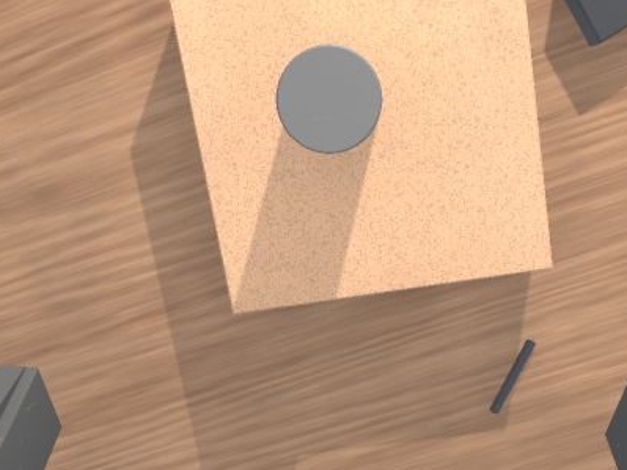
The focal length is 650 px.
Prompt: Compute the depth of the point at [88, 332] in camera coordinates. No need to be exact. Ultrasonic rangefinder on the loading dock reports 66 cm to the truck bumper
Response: 30 cm

